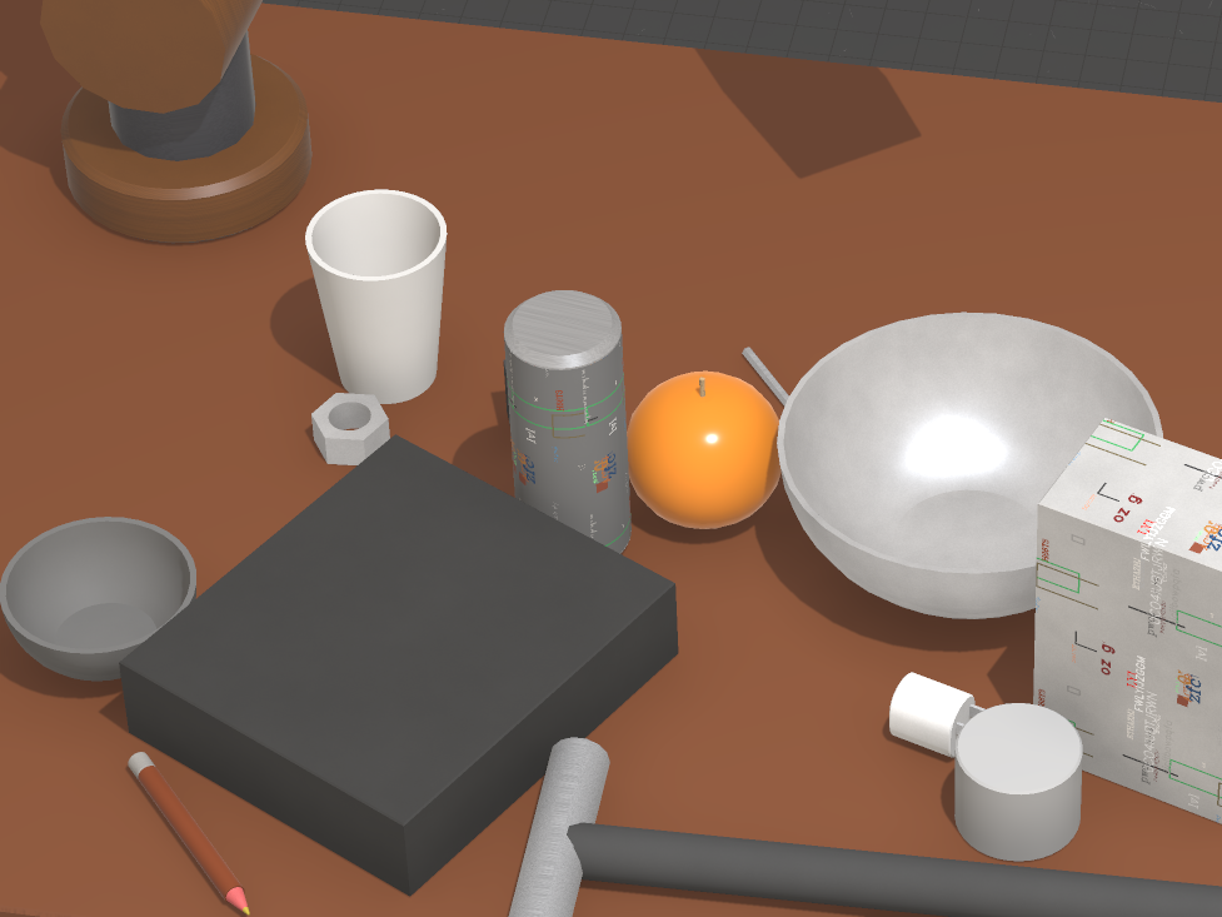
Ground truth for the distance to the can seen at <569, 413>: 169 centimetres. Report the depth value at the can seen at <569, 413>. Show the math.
Depth = 169.0 cm (from the question)
So the depth is 169.0 cm.
